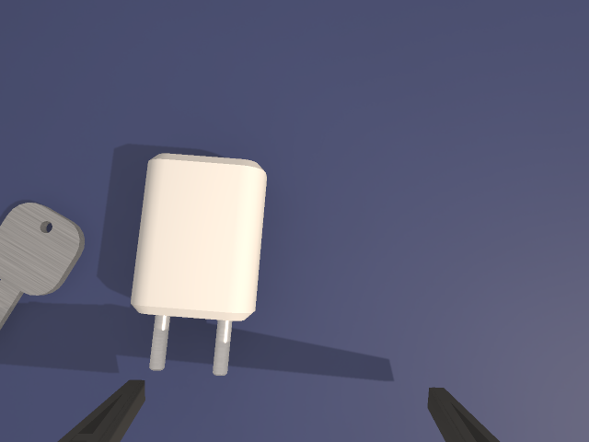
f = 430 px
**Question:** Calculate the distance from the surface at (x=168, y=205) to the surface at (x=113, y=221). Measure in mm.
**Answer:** 32 mm.

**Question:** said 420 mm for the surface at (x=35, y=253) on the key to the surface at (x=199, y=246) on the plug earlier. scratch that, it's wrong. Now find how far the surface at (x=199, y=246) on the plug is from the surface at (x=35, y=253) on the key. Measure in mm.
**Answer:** 60 mm.

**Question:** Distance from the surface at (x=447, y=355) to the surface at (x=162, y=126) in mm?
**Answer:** 123 mm.

